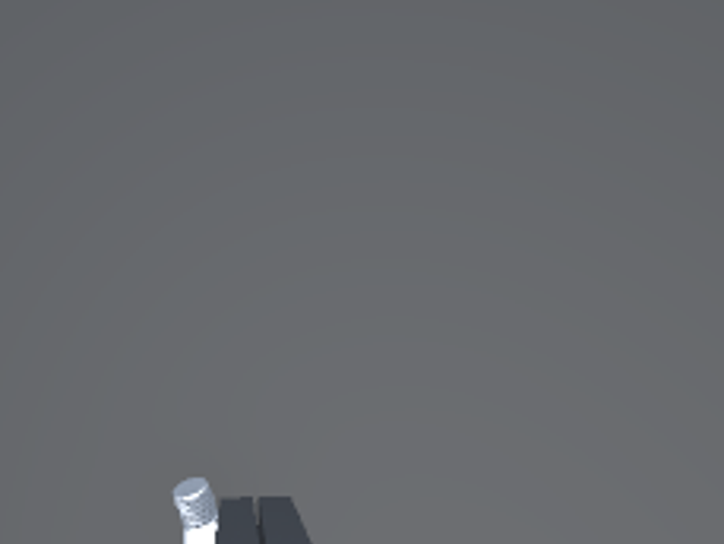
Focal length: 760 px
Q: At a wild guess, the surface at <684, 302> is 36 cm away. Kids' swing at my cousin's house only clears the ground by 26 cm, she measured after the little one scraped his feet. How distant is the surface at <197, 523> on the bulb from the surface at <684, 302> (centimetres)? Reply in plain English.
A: In the real scene, the surface at <197, 523> on the bulb and the surface at <684, 302> are separated by 16.7 cm, point to point.
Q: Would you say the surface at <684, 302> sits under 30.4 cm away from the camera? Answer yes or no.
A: yes
